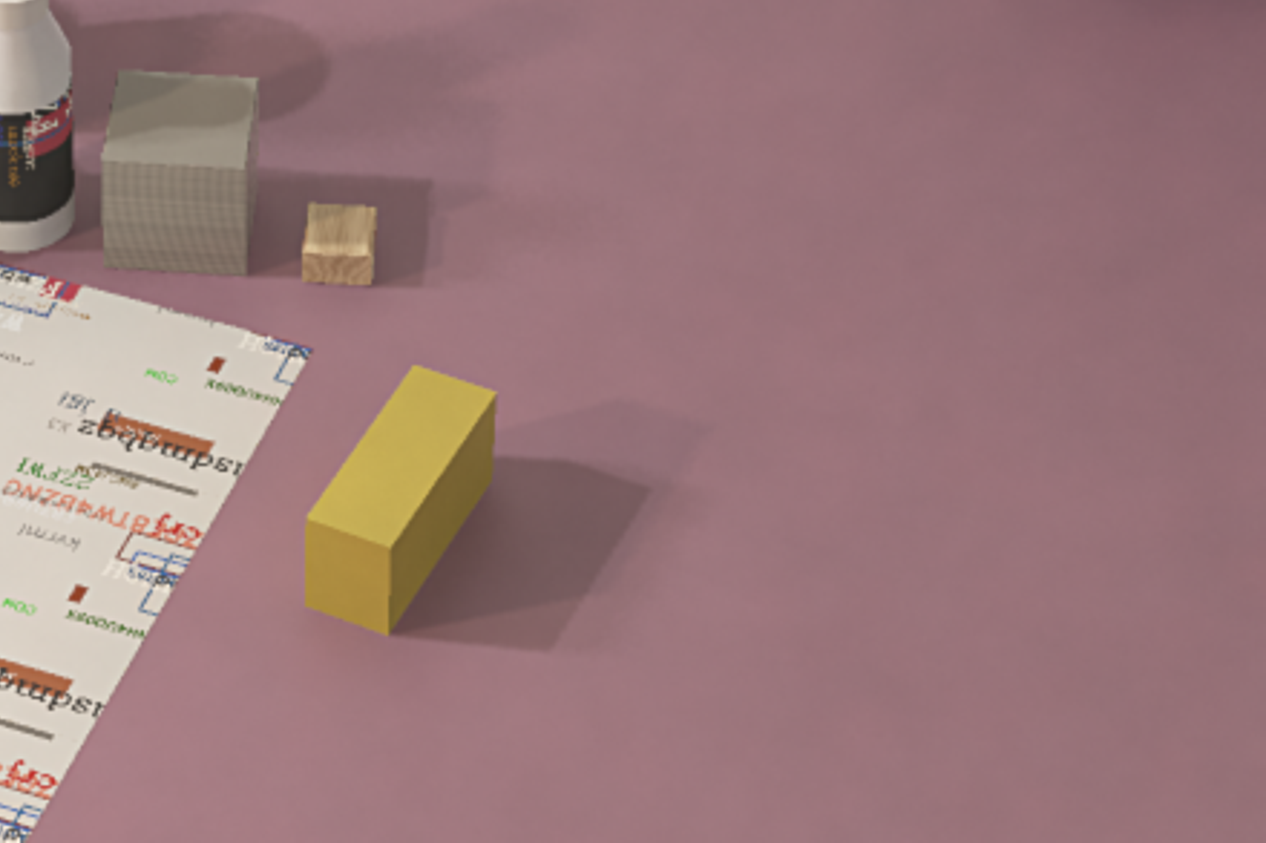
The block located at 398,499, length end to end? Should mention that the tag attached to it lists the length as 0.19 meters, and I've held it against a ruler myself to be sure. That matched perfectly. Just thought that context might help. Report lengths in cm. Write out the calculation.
Physical span ≈ 19.0 cm (as stated)
So the length is 19.0 cm.
